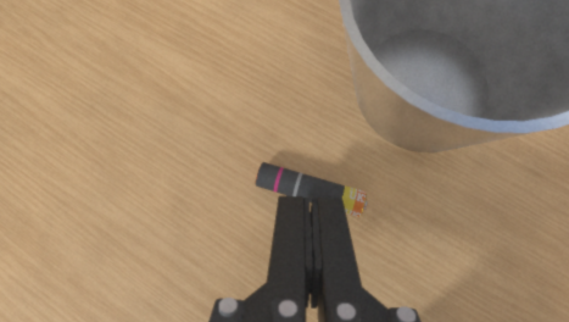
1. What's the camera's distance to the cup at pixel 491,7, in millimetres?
164 millimetres
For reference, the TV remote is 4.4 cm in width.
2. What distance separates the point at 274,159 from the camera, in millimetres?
185 millimetres
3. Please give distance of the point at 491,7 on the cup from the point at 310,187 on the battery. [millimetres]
100 millimetres
